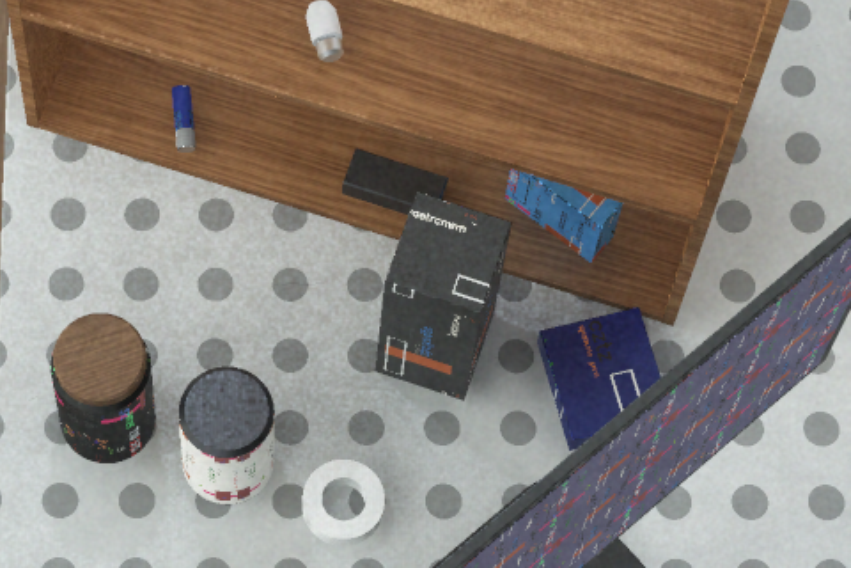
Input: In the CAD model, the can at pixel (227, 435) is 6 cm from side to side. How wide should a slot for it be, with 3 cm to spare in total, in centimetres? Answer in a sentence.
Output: That would be 9 cm.
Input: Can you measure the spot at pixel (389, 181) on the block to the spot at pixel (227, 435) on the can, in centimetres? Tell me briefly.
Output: Straight line: 25 cm.
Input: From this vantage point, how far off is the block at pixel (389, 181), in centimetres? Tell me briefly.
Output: Depth: 227 cm.
